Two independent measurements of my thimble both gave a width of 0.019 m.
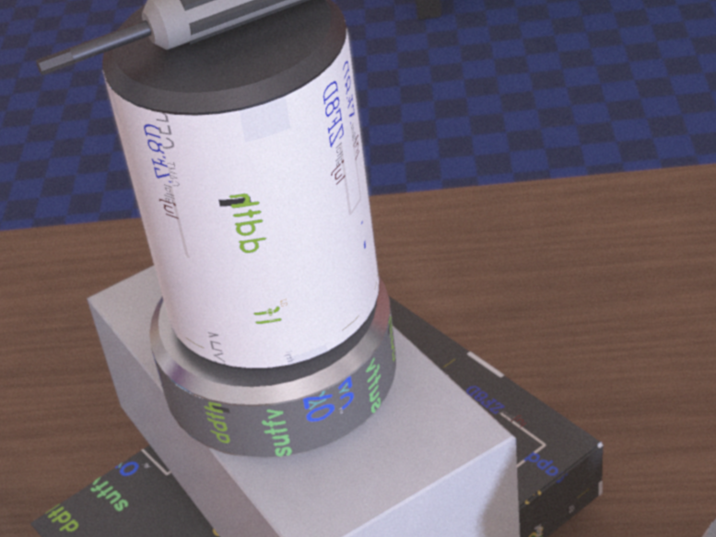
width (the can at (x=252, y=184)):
0.071 m.
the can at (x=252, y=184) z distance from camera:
0.389 m.
